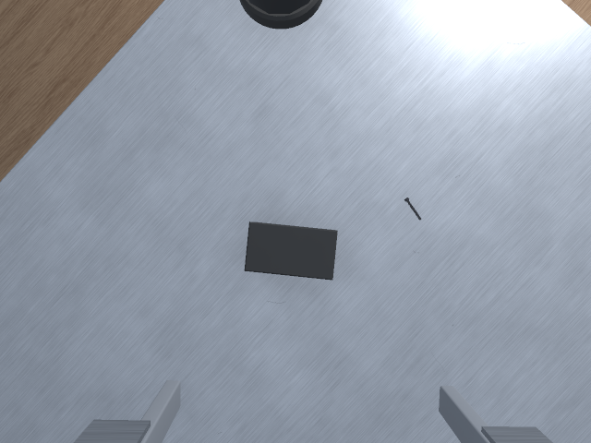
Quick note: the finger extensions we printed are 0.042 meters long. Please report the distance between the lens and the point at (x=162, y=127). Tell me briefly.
0.423 meters, roughly.

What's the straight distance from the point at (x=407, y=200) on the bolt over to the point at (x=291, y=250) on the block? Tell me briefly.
About 0.129 meters apart.

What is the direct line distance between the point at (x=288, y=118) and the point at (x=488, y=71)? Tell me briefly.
Around 0.205 meters.

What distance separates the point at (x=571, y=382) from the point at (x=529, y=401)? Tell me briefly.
Around 0.045 meters, point to point.

